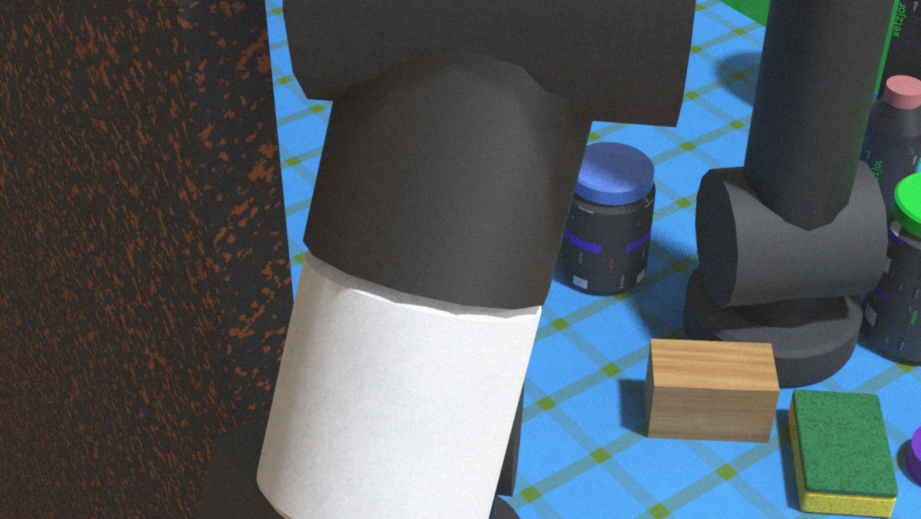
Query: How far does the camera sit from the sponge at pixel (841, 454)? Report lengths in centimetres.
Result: 89.5
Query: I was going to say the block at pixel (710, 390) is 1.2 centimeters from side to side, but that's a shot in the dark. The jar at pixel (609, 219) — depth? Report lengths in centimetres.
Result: 100.5
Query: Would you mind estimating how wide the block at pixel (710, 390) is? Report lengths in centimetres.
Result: 8.9
